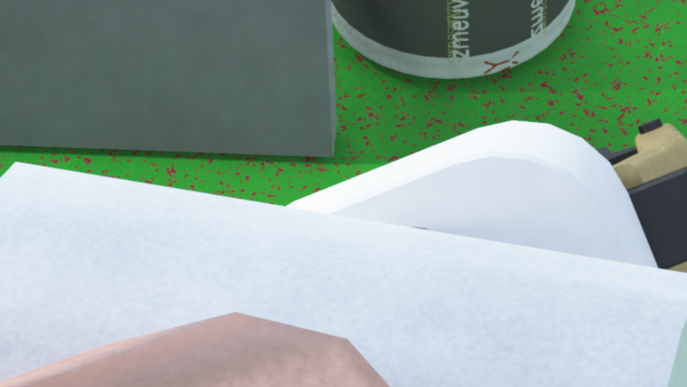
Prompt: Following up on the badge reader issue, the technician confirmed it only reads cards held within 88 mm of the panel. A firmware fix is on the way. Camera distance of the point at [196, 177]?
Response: ~996 mm

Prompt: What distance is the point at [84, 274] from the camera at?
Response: ~383 mm

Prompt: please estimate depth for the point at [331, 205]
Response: ~541 mm

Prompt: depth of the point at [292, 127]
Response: ~988 mm

